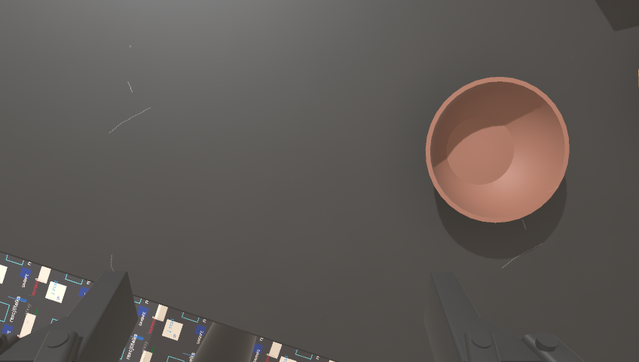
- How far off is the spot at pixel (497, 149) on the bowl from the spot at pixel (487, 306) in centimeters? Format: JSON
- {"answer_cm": 11.8}
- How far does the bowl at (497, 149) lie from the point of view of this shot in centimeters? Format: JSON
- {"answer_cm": 33.7}
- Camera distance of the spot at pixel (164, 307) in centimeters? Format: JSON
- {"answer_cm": 129.6}
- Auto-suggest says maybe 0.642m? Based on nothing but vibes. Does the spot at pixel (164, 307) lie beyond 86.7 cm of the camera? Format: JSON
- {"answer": true}
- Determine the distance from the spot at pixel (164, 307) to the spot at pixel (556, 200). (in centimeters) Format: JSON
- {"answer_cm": 118}
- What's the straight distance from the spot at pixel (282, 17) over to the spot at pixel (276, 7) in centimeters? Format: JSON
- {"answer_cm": 0.8}
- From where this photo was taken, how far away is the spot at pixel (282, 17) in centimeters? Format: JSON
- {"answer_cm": 33}
